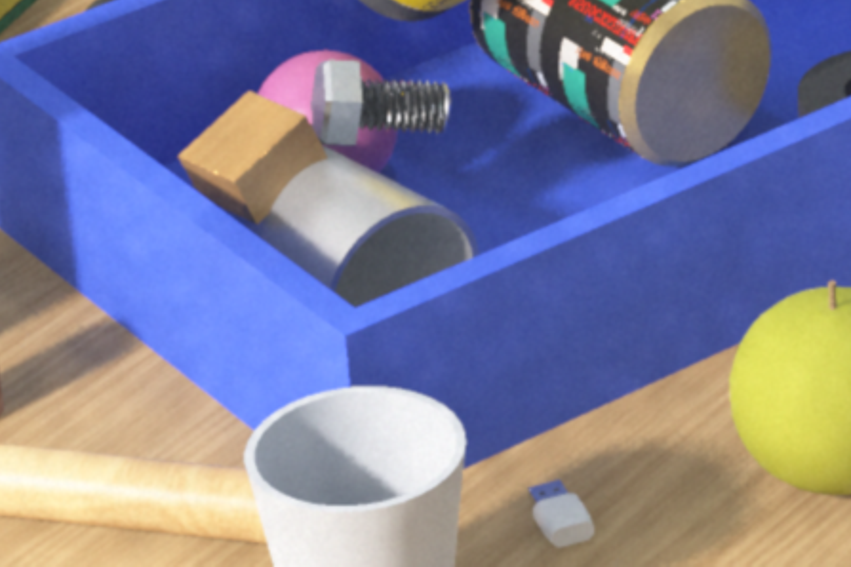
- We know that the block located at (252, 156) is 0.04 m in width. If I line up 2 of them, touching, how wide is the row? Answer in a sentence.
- Going by the figure you gave, it's 0.08 m.
